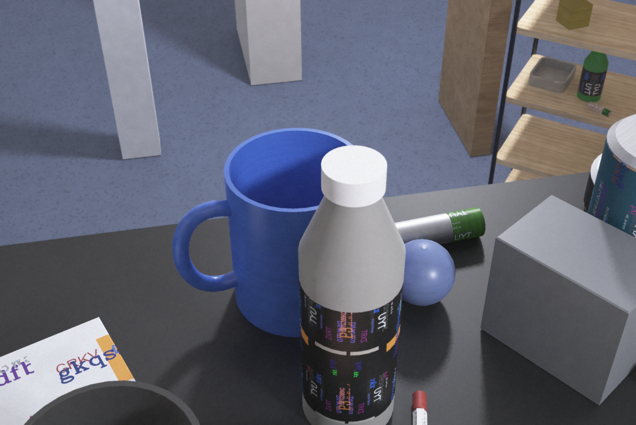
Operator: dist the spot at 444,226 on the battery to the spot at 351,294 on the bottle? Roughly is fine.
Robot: 20 centimeters
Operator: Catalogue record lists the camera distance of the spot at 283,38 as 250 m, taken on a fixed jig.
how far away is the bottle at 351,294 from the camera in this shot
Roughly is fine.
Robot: 40 centimeters
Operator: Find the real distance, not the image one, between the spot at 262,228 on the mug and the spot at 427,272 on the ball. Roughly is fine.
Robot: 11 centimeters
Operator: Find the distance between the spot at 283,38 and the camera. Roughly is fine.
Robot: That 250 m doesn't fit this picture. I'd estimate 246 centimeters.
